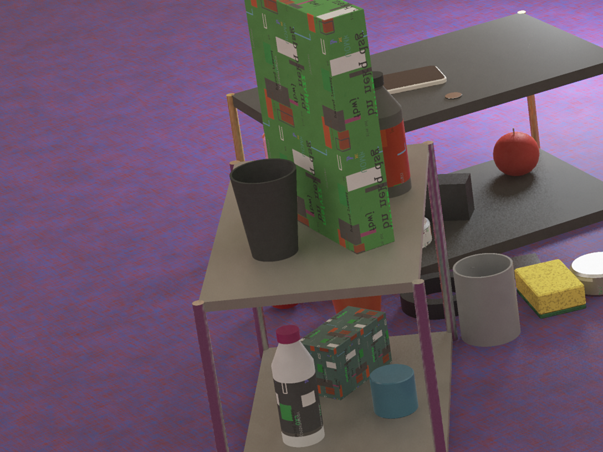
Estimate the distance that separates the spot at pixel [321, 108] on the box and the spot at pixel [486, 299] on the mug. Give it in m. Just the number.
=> 0.53
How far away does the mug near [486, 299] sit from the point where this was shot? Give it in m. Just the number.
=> 3.52
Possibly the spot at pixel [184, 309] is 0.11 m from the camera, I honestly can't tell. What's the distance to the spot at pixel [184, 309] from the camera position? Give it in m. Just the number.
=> 3.81
